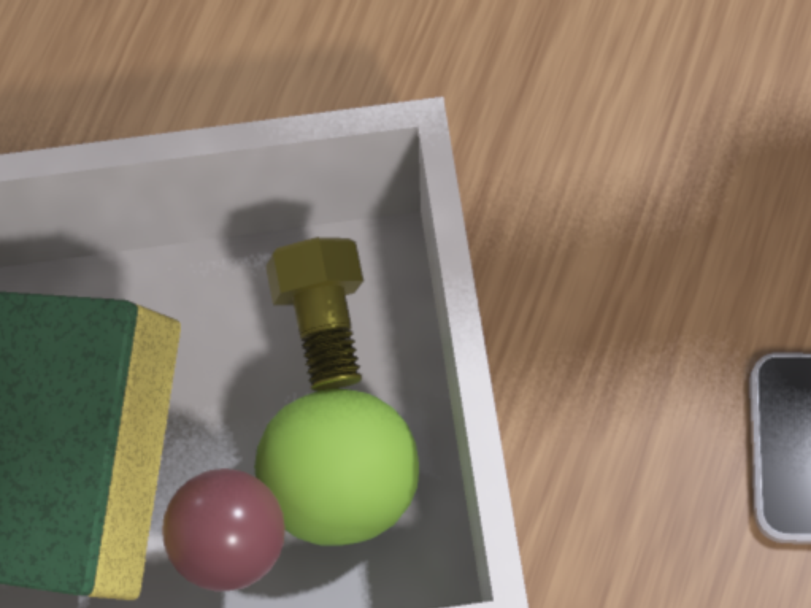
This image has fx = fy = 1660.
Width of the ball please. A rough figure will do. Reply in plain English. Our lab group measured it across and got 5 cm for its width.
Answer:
5 cm wide.
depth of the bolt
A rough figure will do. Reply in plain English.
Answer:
That's 72 cm.
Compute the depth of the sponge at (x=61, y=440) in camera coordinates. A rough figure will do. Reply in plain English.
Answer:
The depth is 68 cm.
